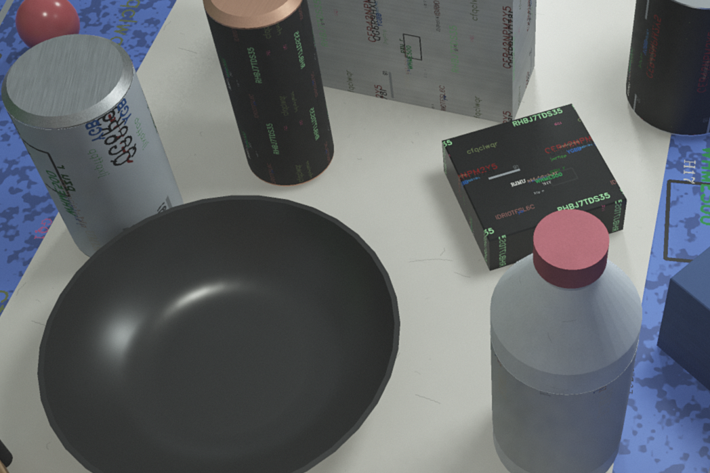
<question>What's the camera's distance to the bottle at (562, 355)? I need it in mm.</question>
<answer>470 millimetres</answer>
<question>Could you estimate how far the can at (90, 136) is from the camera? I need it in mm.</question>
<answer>569 millimetres</answer>
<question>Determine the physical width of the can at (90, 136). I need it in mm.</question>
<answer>65 millimetres</answer>
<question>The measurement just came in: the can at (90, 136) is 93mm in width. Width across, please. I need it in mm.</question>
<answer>93 millimetres</answer>
